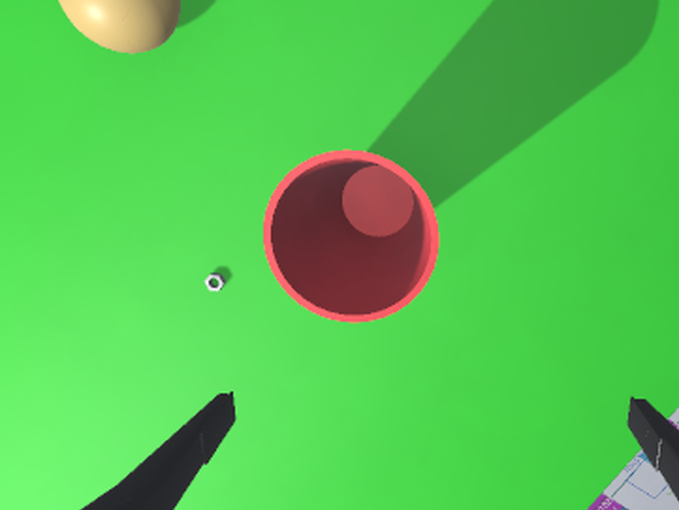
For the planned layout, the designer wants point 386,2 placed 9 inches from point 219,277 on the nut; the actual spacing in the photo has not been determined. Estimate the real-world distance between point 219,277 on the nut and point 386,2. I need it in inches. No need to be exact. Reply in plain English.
Around 7 inches, point to point.
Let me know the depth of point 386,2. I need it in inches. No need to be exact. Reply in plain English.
Close to 11 inches.
